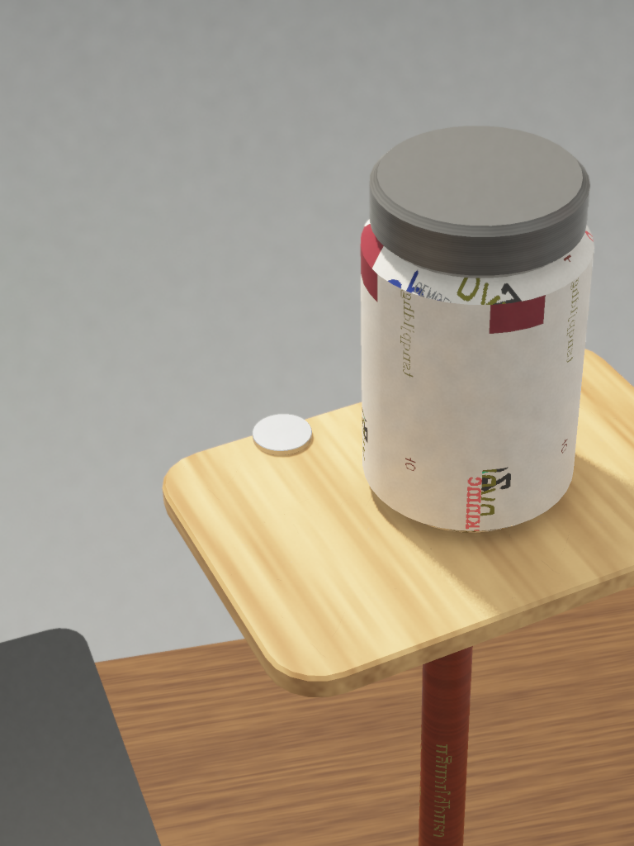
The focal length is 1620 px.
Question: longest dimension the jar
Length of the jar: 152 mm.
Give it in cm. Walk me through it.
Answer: Actual span ~ 15.2 cm (given)
No estimate is needed, so the answer is 15.2 cm.
